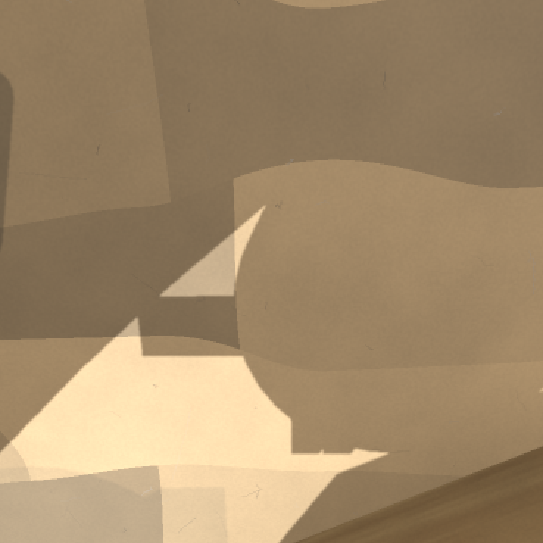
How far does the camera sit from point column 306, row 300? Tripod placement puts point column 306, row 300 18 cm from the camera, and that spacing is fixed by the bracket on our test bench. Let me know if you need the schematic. 18 cm
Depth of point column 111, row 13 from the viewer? 15.2 cm
